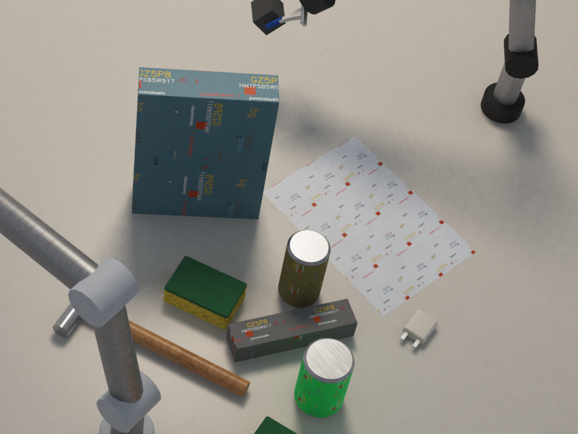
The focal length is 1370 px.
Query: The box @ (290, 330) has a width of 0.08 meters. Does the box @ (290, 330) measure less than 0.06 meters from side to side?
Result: no
